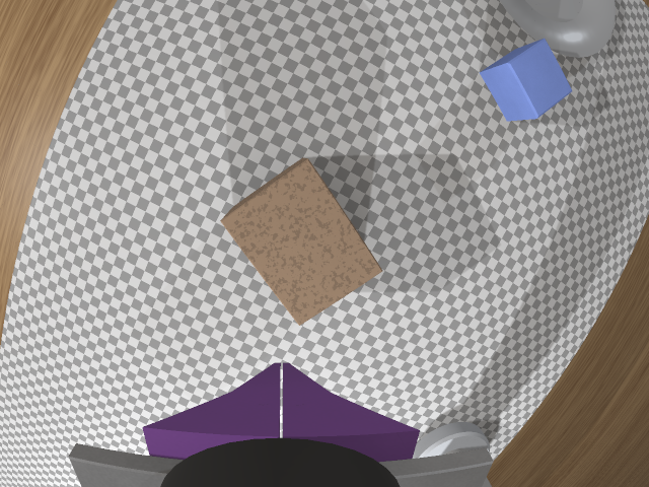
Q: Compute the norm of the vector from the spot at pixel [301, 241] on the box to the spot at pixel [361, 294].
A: 10.1 cm
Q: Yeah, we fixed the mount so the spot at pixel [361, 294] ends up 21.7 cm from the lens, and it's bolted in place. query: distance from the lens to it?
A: 21.7 cm
